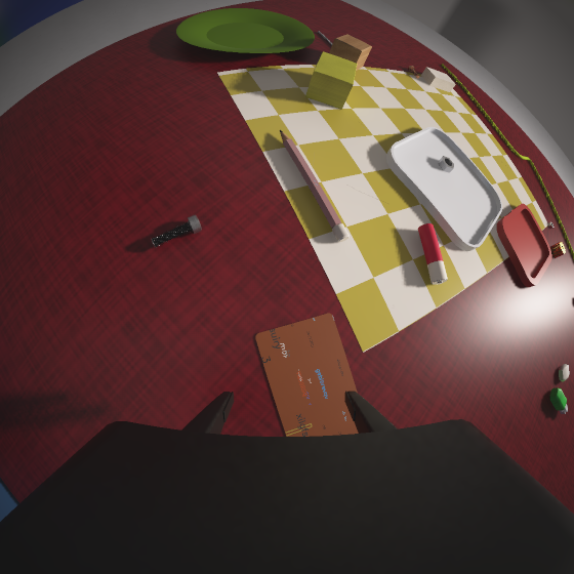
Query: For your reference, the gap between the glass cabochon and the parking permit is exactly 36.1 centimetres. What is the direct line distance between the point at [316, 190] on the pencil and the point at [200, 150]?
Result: 10.2 centimetres.
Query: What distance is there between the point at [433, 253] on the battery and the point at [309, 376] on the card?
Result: 13.8 centimetres.
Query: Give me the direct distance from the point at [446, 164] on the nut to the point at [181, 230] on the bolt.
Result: 26.9 centimetres.
